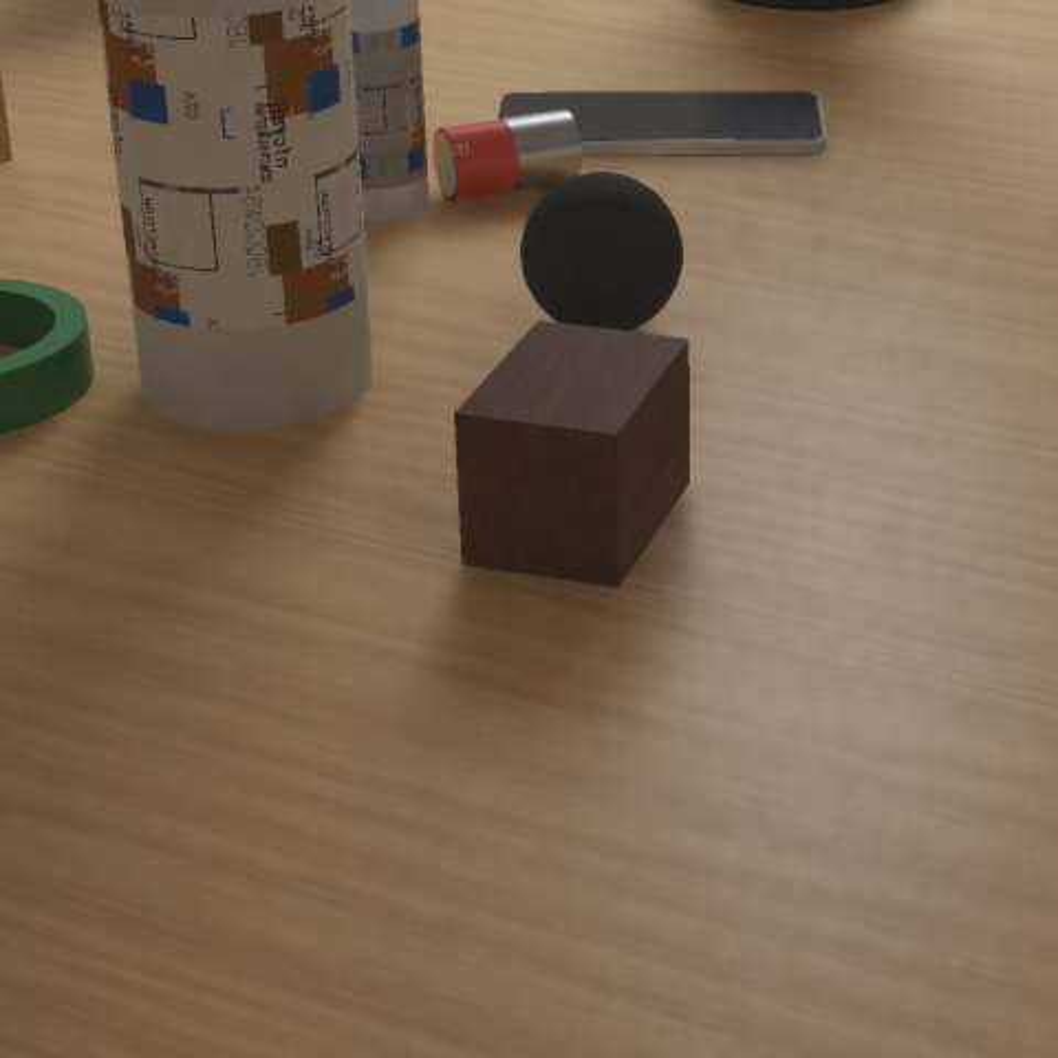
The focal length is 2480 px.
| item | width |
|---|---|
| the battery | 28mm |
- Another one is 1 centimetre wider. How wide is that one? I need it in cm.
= 3.8
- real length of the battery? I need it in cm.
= 5.9
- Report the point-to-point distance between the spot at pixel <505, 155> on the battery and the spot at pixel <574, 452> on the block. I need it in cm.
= 31.9
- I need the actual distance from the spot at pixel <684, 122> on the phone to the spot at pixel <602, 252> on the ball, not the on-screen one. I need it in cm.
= 23.8
